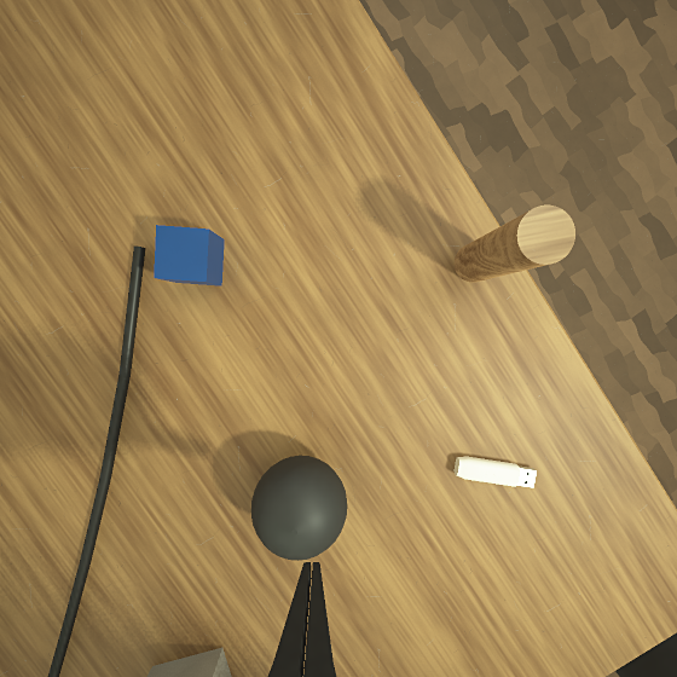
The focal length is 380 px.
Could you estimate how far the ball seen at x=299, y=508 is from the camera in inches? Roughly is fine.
Roughly 8 inches
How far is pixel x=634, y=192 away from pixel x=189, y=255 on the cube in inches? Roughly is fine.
Roughly 50 inches
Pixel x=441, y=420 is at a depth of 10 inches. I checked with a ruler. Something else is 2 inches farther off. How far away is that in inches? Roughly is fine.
12 inches
